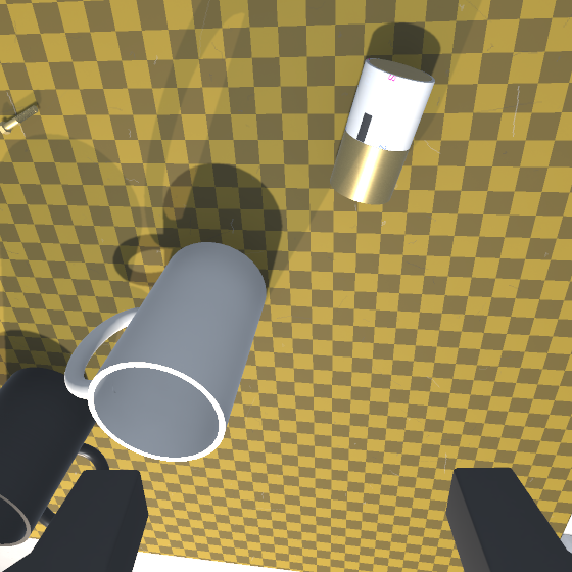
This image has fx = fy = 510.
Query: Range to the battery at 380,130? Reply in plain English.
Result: The camera sees the battery at 380,130 at a depth of 233 millimeters.
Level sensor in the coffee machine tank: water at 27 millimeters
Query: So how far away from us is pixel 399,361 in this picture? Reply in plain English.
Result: The scene depth at pixel 399,361 is 349 millimeters.
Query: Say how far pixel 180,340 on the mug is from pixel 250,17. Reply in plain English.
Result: The 3D distance between pixel 180,340 on the mug and pixel 250,17 comes to 158 millimeters.
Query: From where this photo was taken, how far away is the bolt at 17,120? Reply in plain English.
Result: The bolt at 17,120 sits 286 millimeters from the camera.
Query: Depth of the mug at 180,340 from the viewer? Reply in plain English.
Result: Along the camera's viewing axis, the mug at 180,340 is 241 millimeters out.
